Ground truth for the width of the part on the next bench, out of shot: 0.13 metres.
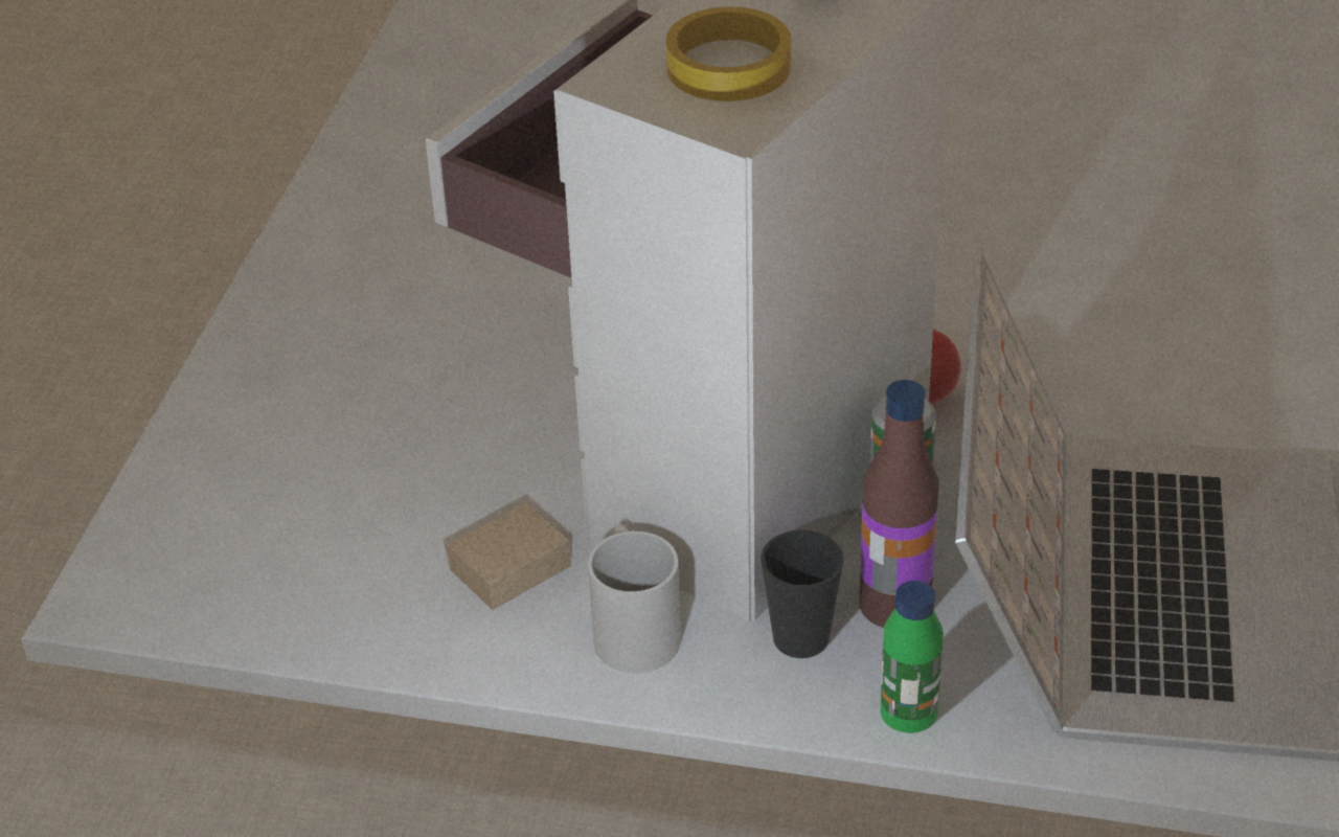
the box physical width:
0.09 metres
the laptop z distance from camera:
1.92 metres
